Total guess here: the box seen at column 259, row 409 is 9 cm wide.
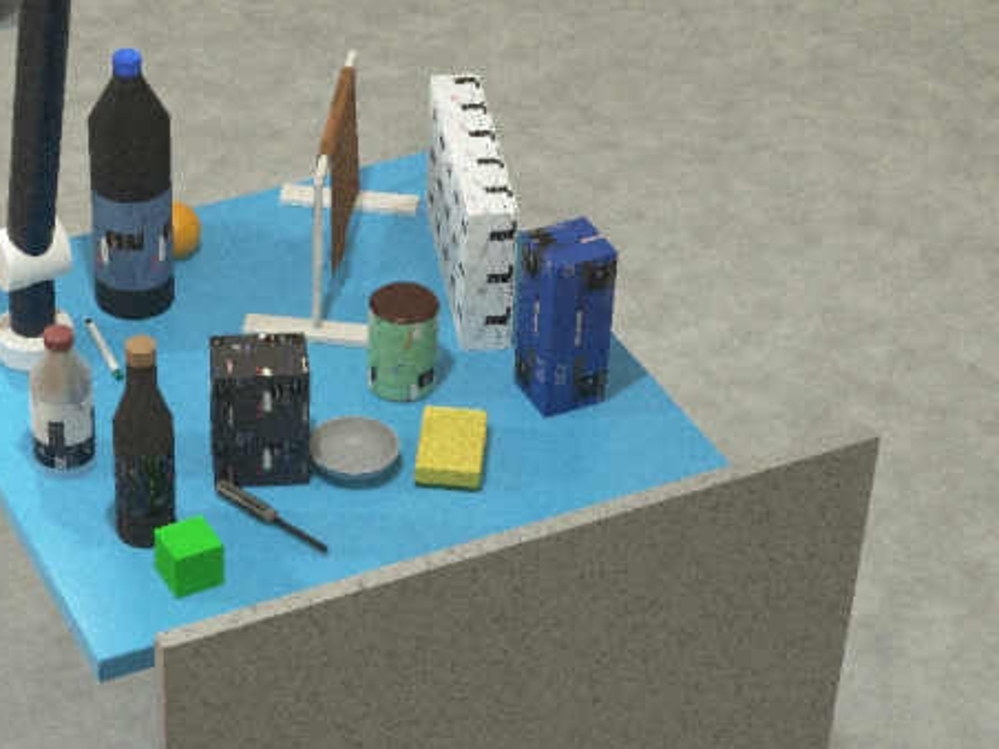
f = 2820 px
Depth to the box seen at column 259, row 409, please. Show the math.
Actual size ~ 9.7 cm
Edges: (211, 409), (308, 409)
Size in the image = 308 - 211 = 97 px
Depth = focal length * actual size / size in the image = 2820 * 9.7 / 97 = 282.0 cm
